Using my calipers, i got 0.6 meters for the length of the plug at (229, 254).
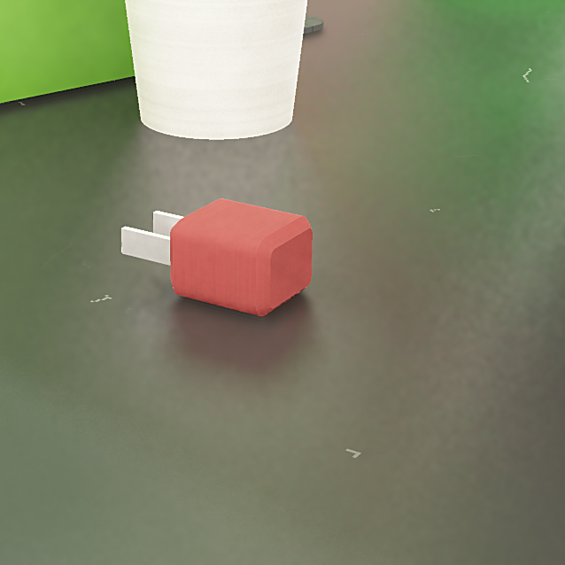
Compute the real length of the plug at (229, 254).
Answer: 0.6 meters can't be right. It looks like about 0.045 meters.
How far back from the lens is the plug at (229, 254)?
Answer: 0.327 meters
